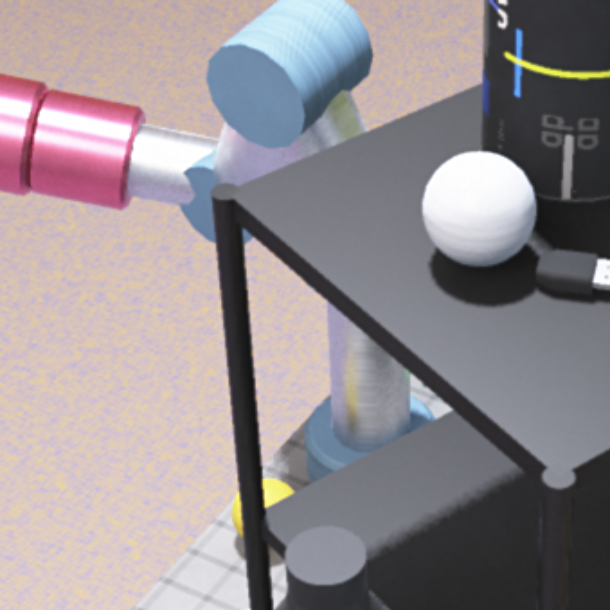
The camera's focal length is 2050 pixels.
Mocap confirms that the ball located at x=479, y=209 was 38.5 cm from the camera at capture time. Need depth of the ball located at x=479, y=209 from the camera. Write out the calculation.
Distance = 38.5 cm (given)
So the depth is 38.5 cm.
